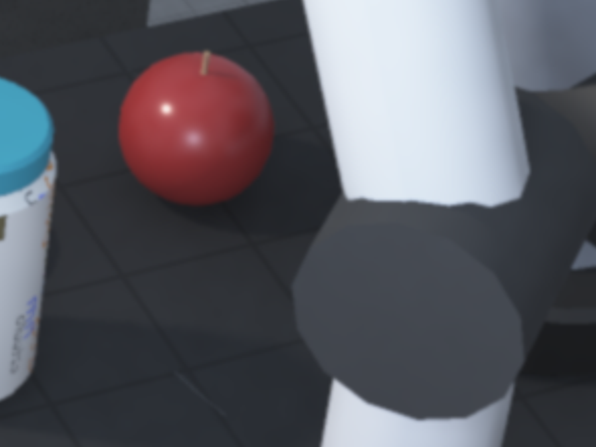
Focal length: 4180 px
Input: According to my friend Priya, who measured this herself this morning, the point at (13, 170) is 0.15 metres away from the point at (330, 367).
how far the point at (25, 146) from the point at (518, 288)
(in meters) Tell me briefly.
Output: 0.2 metres
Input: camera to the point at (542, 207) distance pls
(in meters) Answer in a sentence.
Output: That's 1.07 metres.
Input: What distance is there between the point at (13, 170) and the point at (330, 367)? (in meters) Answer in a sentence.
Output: It comes to 0.15 metres.
